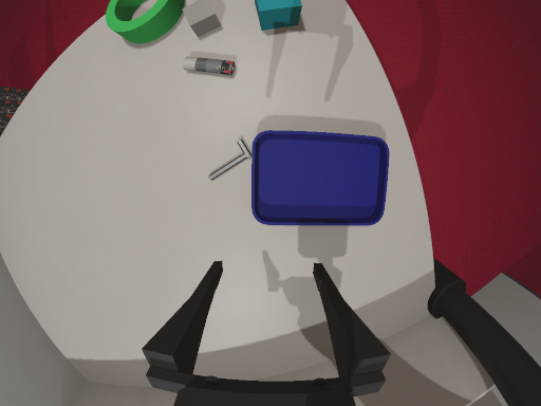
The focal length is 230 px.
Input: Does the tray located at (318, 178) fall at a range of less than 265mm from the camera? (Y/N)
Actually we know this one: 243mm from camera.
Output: Y
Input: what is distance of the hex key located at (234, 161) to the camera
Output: 237mm
